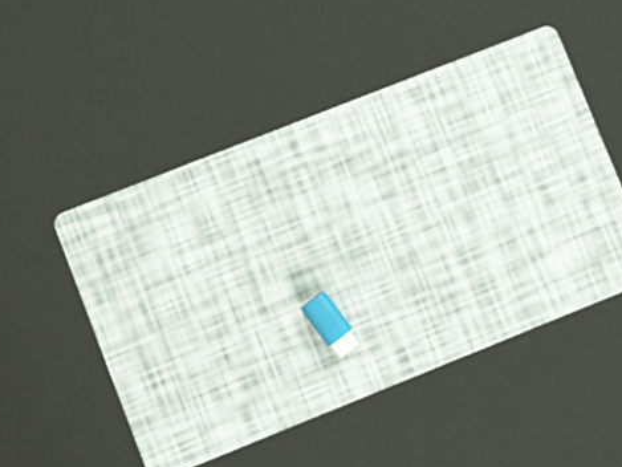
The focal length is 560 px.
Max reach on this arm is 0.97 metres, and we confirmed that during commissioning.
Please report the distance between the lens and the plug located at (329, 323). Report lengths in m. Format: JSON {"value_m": 0.421}
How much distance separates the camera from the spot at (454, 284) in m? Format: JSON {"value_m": 0.439}
